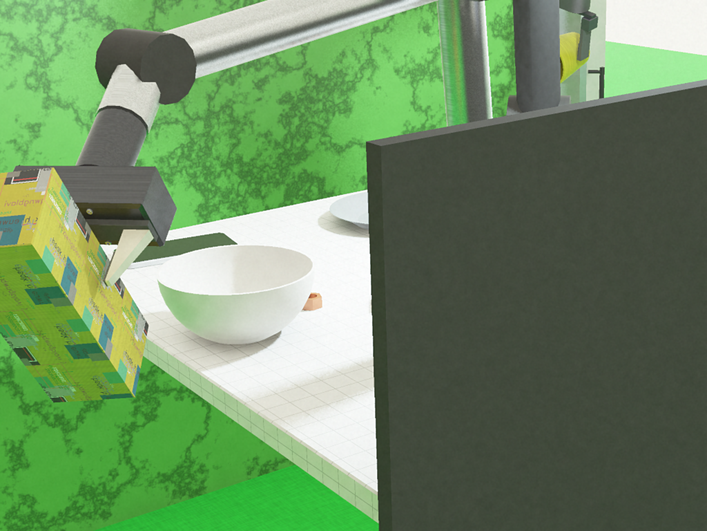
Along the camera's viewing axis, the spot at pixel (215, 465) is 236.2 centimeters out.
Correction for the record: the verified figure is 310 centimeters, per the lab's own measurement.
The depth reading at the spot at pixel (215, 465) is 310 centimeters.
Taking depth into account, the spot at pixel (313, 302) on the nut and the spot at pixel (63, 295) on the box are 77.1 centimeters apart.
